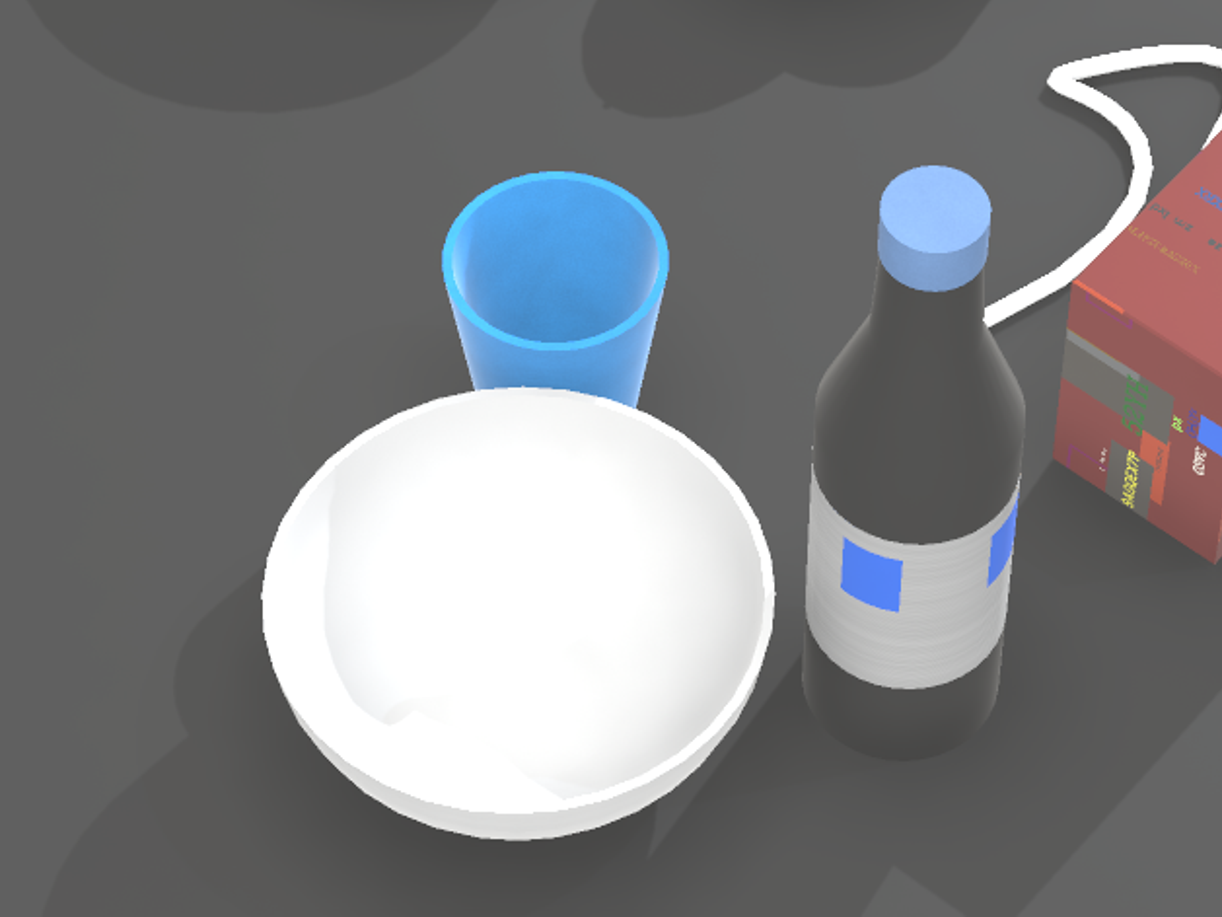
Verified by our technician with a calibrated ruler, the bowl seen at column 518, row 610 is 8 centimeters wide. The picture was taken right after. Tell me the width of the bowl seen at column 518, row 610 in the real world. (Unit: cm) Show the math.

Actual size ≈ 8.0 cm (your figure)
There's nothing to calculate: the width is 8.0 cm.
